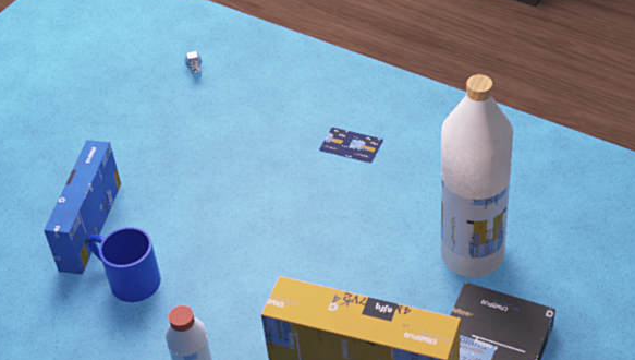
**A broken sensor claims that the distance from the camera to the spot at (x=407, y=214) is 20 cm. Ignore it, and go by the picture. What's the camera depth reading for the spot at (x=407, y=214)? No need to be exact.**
165 cm

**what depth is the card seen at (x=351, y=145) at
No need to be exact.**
175 cm

